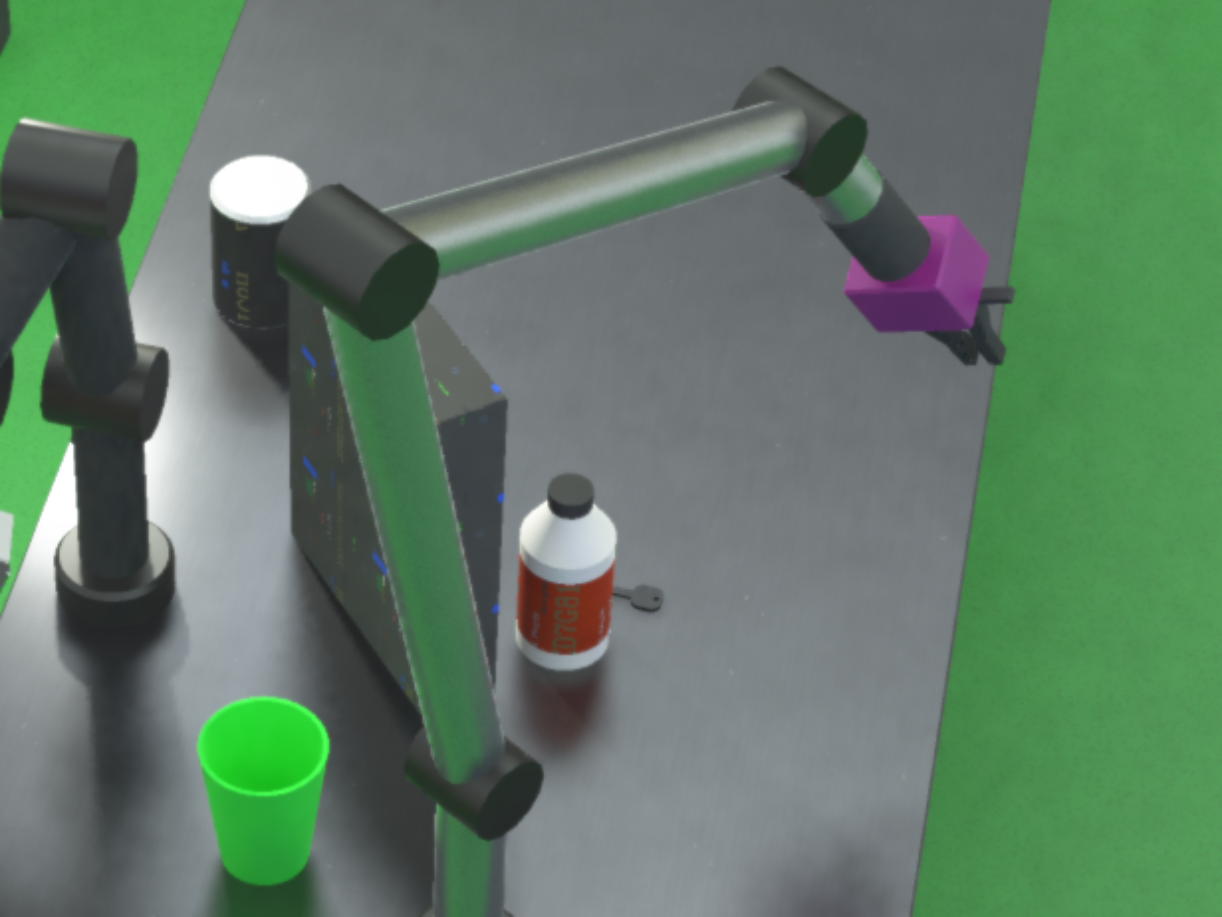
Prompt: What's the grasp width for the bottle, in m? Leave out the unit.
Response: 0.06

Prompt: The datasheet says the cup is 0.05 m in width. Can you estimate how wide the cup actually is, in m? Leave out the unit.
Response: 0.05

